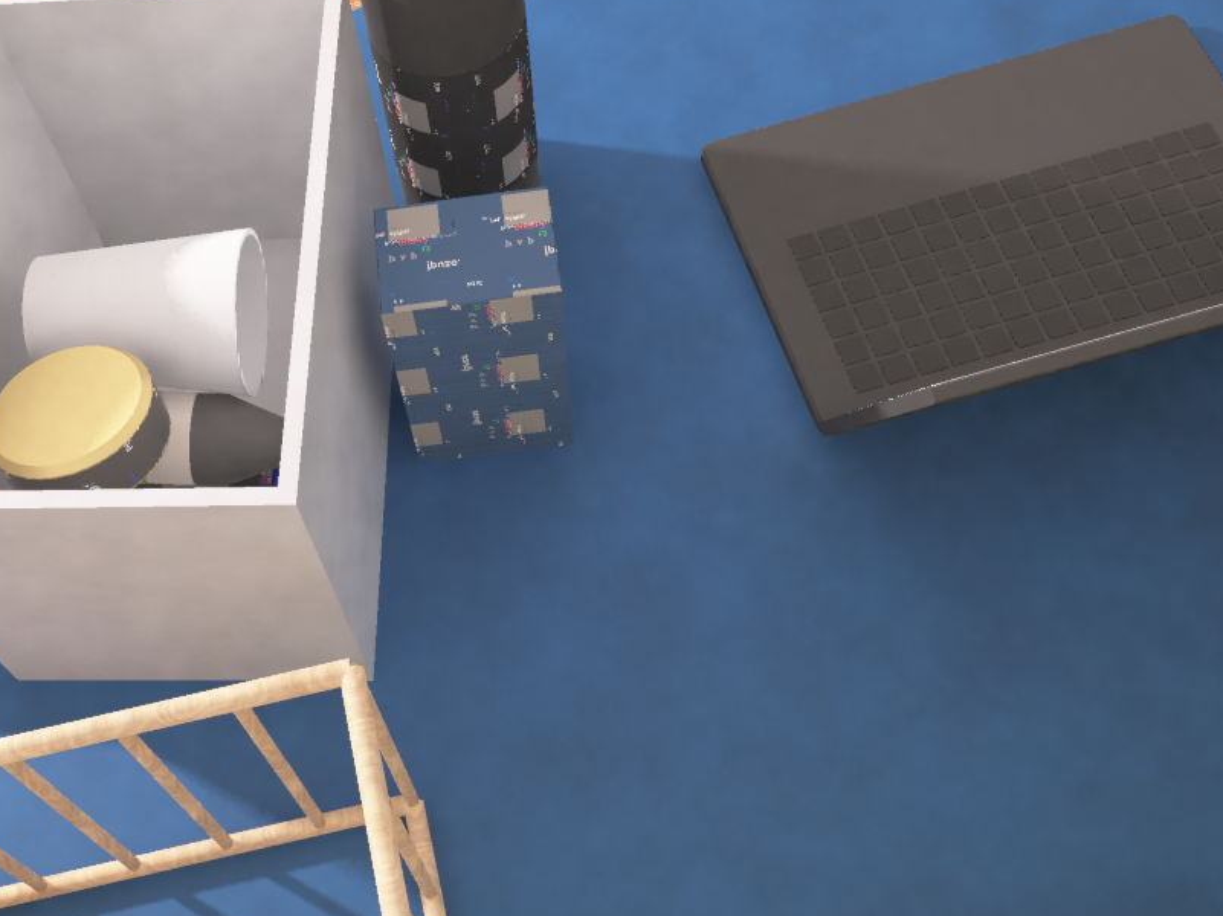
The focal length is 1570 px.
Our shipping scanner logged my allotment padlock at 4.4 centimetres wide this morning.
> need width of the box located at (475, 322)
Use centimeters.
Approximately 8.8 centimeters.
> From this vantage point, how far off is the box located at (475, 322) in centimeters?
78.2 centimeters or so.
